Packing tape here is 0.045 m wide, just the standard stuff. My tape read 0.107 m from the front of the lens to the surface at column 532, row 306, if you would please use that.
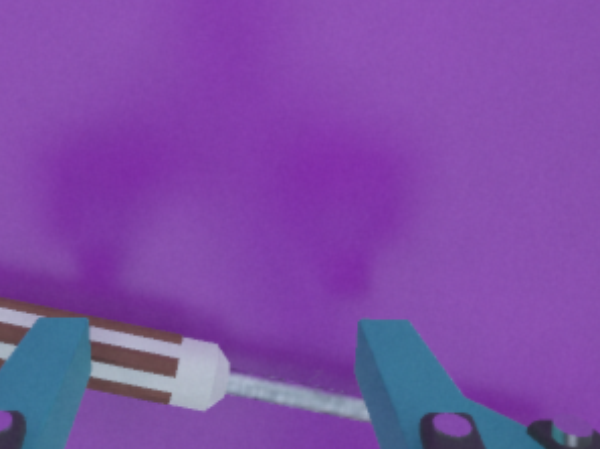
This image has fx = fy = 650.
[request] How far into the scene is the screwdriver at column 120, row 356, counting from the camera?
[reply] Approx. 0.092 m
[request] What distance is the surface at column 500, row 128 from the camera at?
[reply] Approx. 0.096 m
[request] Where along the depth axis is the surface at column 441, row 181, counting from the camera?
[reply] Approx. 0.098 m
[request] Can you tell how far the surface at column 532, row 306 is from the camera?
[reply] 0.107 m
